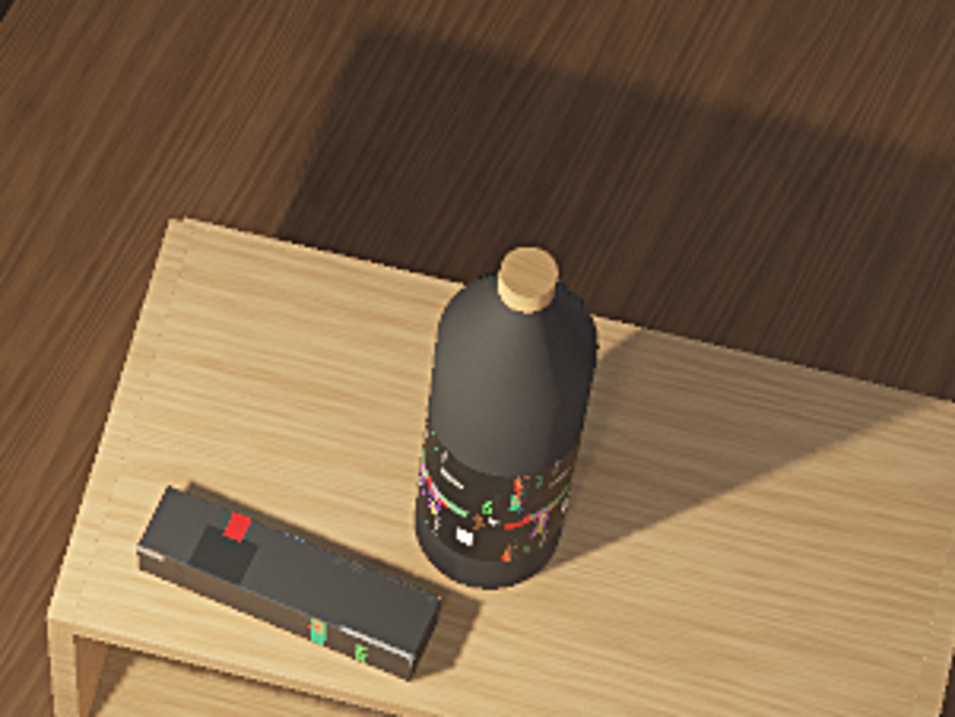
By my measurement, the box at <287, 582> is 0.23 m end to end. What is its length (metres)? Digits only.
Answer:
0.23
